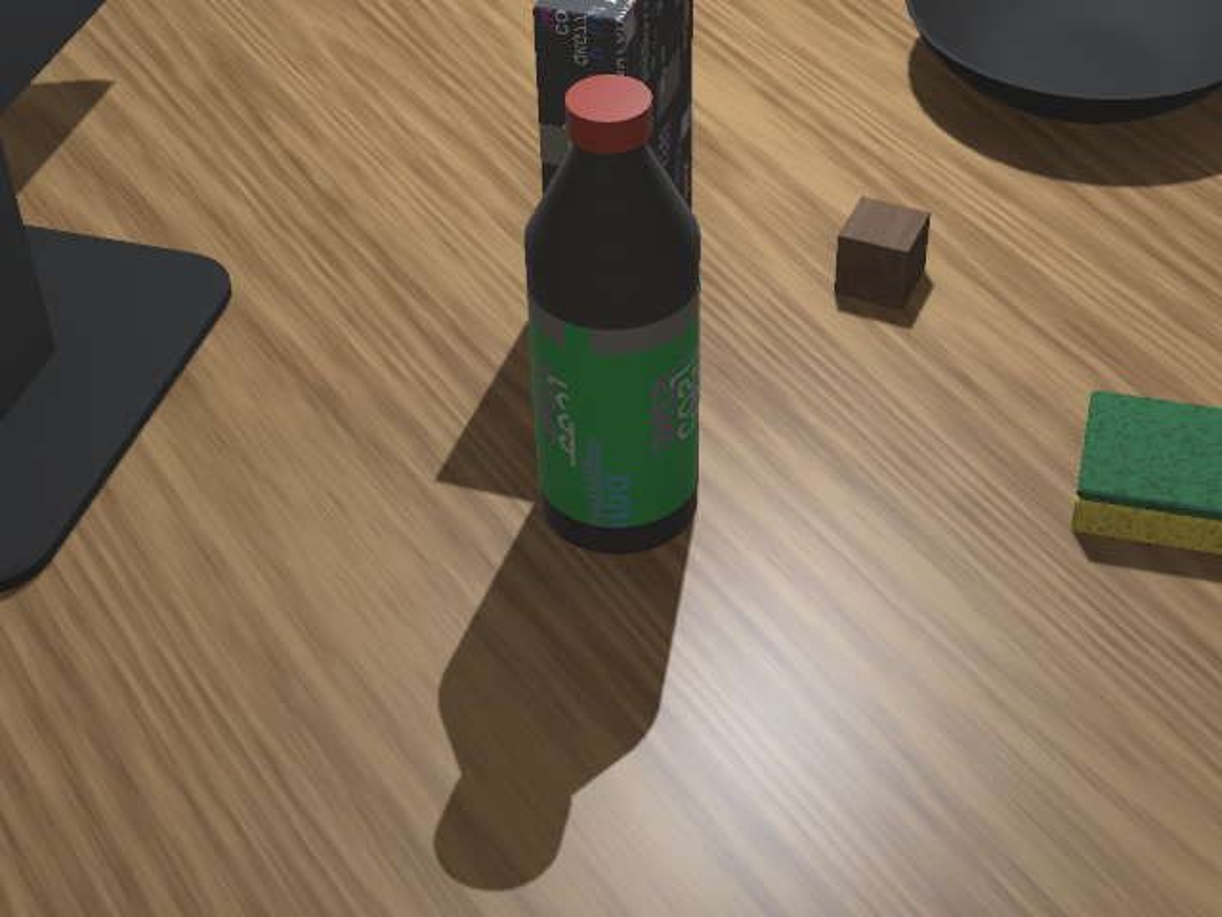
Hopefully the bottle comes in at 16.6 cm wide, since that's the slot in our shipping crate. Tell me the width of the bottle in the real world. ~6.2 cm
